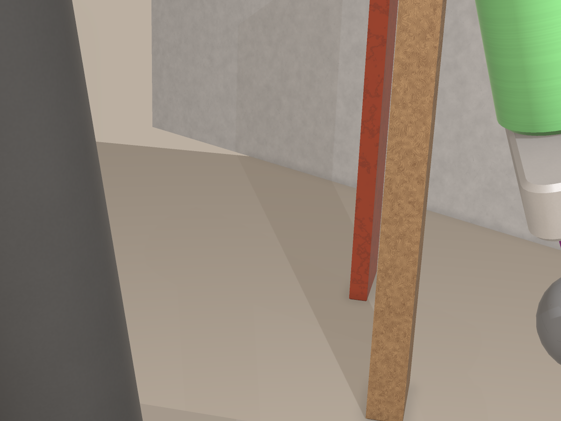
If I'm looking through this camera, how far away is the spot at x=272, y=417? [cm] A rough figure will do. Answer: ~222cm
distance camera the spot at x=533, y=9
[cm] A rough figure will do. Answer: ~36cm
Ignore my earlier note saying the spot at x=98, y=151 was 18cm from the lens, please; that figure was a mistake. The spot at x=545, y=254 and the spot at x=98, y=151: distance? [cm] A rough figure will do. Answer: ~263cm
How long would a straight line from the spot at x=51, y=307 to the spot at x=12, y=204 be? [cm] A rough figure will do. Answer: ~3cm
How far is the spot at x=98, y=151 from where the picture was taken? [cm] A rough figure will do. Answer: ~489cm
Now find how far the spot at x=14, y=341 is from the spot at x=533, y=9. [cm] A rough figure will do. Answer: ~26cm
